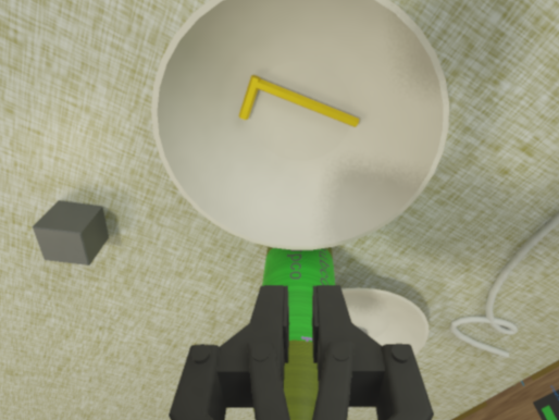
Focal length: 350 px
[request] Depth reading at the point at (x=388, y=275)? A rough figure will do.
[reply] 13 inches.
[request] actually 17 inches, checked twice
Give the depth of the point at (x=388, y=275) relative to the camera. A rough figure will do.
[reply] 17 inches.
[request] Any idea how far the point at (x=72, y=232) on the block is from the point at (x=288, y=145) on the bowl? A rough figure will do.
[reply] 9 inches.
